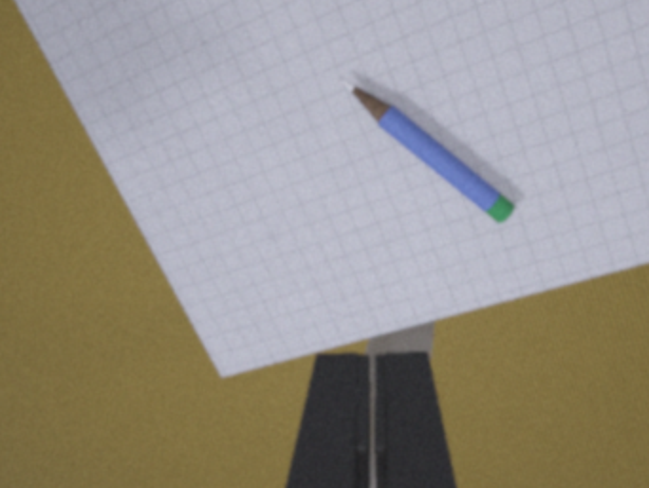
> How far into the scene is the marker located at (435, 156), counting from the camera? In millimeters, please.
347
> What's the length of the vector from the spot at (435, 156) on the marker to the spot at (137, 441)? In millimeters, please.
1828
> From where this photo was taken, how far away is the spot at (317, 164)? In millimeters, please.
387
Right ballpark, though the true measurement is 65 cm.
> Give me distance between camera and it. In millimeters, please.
650
